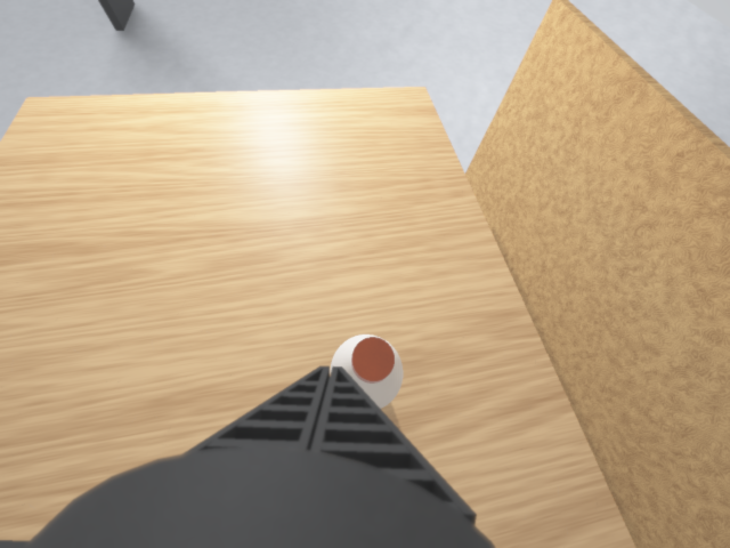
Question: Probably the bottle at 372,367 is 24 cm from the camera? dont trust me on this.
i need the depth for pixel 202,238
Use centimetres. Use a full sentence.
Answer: The camera sees pixel 202,238 at a depth of 44.3 cm.

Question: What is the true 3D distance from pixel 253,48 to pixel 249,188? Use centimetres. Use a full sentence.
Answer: Going straight from pixel 253,48 to pixel 249,188 covers 232.8 cm.

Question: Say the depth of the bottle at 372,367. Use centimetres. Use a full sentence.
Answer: The distance from the camera to the bottle at 372,367 is 19 cm.

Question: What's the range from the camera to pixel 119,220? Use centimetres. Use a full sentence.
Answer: Measured from the camera, pixel 119,220 is 44.6 cm away.

